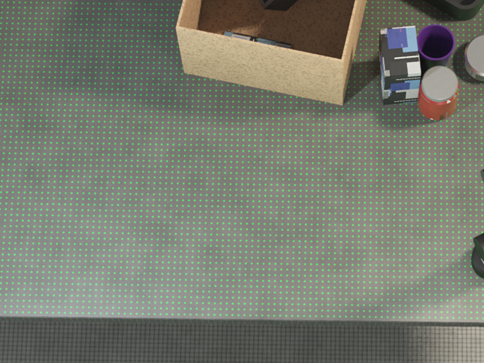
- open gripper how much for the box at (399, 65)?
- The true width of the box at (399, 65) is 0.07m.
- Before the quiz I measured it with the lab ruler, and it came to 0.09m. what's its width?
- In reality, the box at (399, 65) is 0.09m wide.
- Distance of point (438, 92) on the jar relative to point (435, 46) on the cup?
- Measured in 3D, the distance from point (435, 46) on the cup to point (438, 92) on the jar is 0.19m.
